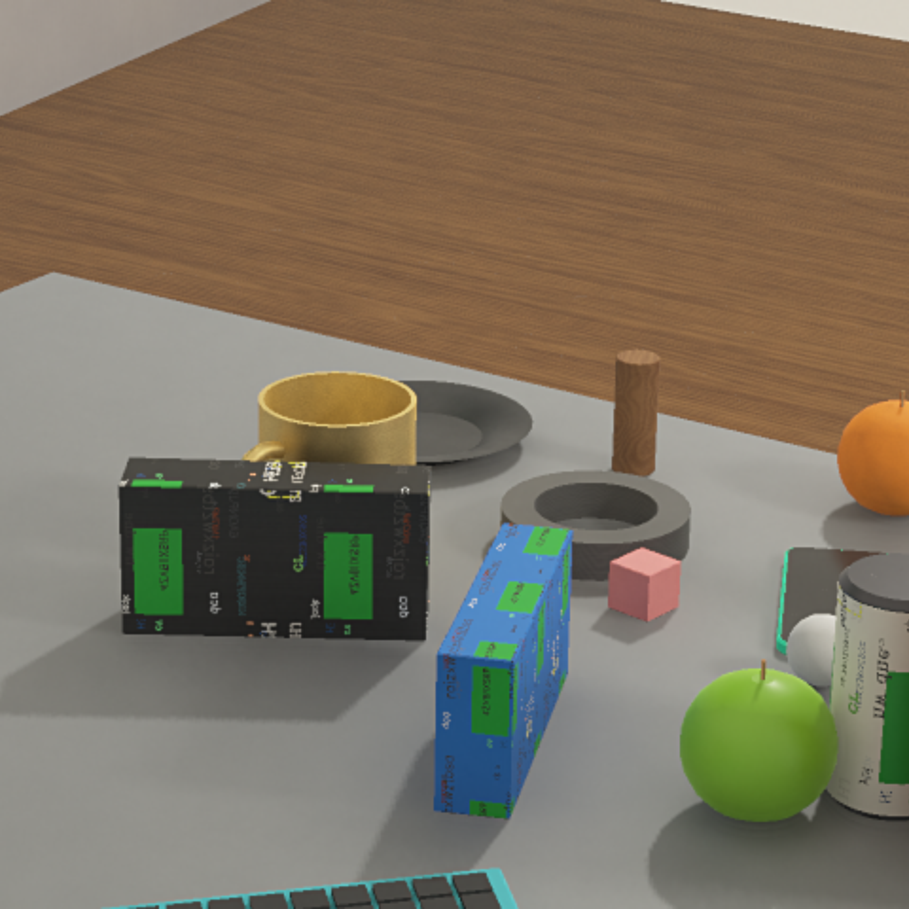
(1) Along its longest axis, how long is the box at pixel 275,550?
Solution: around 0.17 m
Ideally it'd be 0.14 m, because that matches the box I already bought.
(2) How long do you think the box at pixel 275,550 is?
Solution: around 0.17 m
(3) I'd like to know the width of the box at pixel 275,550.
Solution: around 0.1 m
